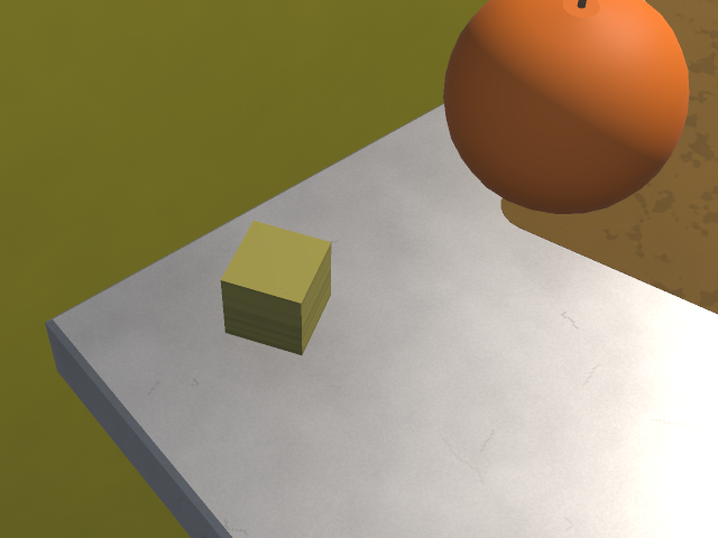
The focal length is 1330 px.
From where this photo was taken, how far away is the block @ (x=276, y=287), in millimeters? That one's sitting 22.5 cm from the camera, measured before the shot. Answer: 225mm
